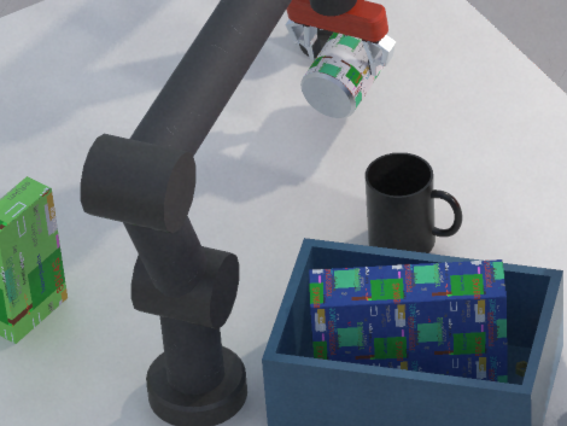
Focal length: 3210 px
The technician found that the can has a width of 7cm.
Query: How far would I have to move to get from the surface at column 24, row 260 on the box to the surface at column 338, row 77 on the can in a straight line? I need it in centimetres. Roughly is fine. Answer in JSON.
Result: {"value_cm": 44}
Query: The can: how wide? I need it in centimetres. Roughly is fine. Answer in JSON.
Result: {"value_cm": 7}
